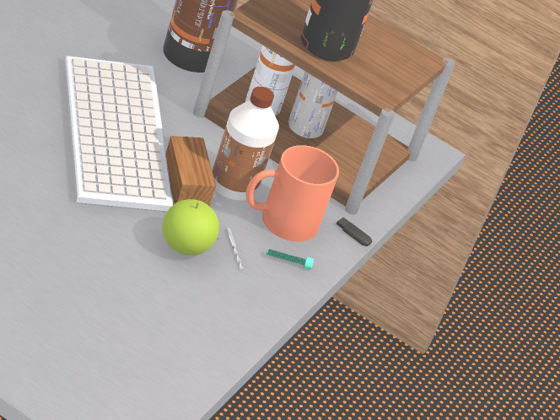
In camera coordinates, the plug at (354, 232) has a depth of 2.55 m.
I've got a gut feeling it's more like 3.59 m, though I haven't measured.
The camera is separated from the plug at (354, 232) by 2.55 m.
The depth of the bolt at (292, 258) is 2.48 m.
